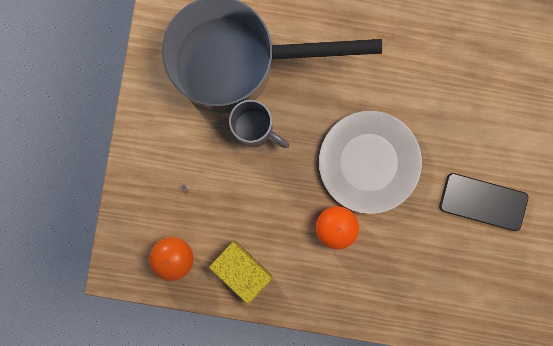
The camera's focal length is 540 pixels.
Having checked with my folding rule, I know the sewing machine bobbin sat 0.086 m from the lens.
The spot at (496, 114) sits 0.928 m from the camera.
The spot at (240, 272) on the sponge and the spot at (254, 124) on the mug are 0.247 m apart.
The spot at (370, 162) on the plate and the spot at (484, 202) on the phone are 0.202 m apart.
